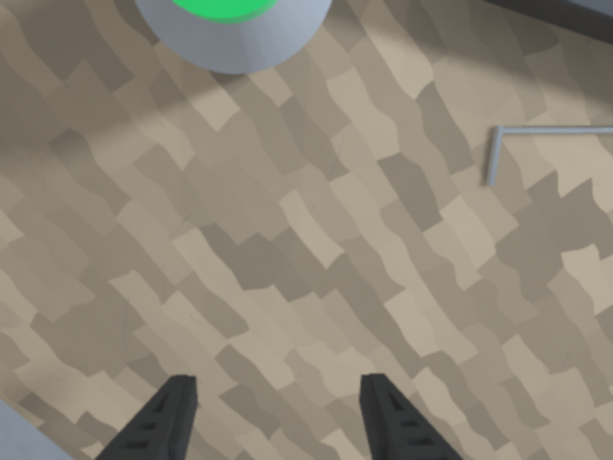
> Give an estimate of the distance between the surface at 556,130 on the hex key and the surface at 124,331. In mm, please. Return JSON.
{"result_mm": 219}
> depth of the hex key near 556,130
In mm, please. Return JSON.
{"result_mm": 199}
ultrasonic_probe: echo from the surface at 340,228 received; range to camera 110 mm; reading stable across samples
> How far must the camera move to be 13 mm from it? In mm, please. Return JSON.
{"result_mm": 97}
